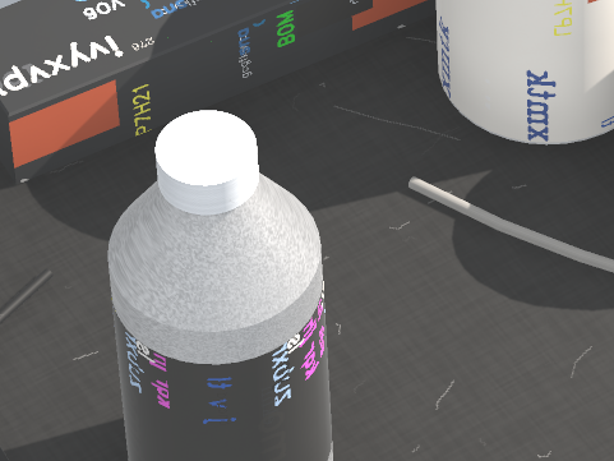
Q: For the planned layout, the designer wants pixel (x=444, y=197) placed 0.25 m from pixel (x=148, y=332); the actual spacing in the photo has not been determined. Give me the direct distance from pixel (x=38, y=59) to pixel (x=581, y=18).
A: About 0.18 m.
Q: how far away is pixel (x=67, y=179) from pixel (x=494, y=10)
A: About 0.16 m.
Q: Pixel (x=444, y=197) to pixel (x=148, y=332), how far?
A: About 0.19 m.
